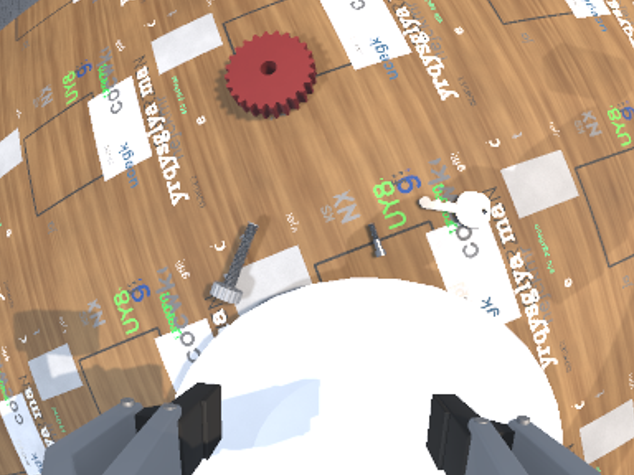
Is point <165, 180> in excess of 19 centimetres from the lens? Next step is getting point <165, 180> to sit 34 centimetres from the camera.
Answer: yes
